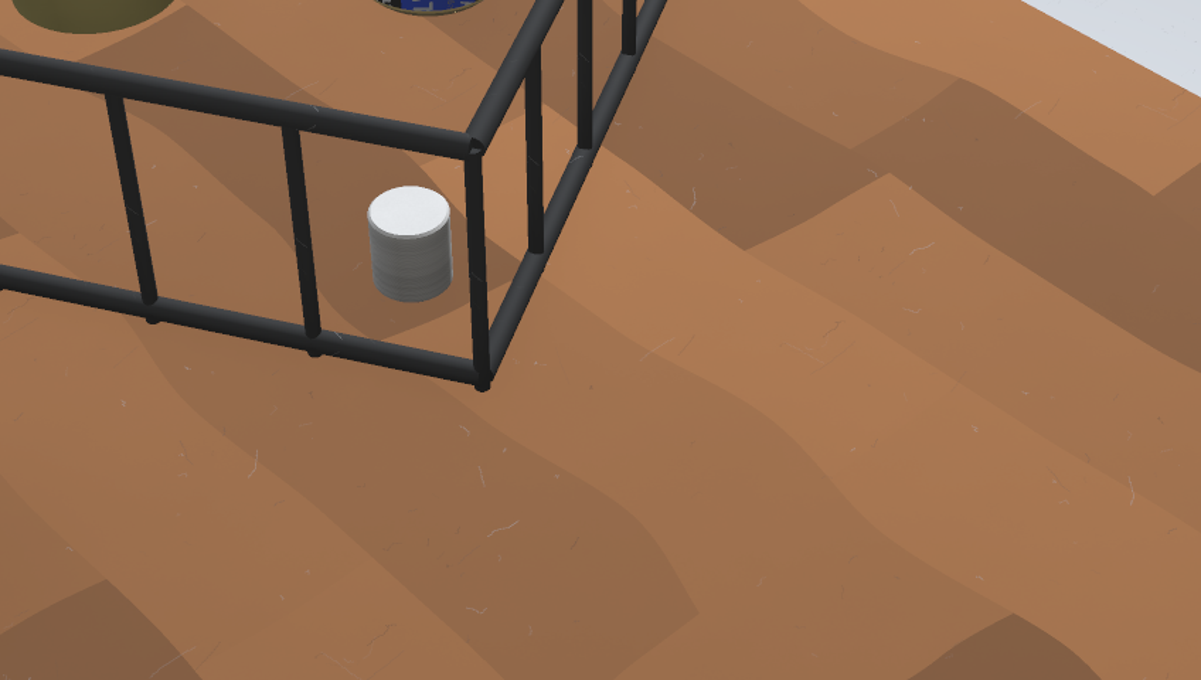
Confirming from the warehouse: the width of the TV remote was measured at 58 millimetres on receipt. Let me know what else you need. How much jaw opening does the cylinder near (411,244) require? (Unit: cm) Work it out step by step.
Depth ~ 63.4 cm
Edge pixels: (369, 246), (450, 242)
Size in pixels = sqrt((450 - 369)**2 + (246 - 242)**2) = 81 px
Focal length ~ 2210 px
Real size = depth * size in pixels / focal length = 63.4 * 81 / 2210 = 2.3 cm
